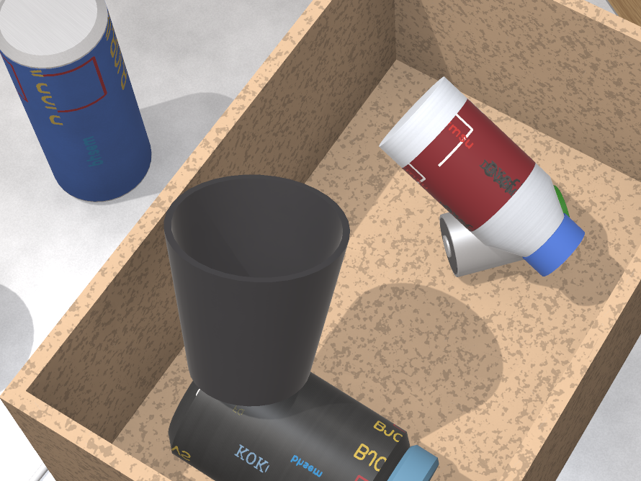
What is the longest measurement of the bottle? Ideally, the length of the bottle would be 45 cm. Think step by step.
Distance: about 70.2 cm
Endpoints: (410, 109), (567, 258)
Size in the image = sqrt((567 - 410)^2 + (258 - 109)^2) = 216 px
Focal length: about 1490 px
Actual size = distance * size in the image / focal length = 70.2 * 216 / 1490 = 10.2 cm
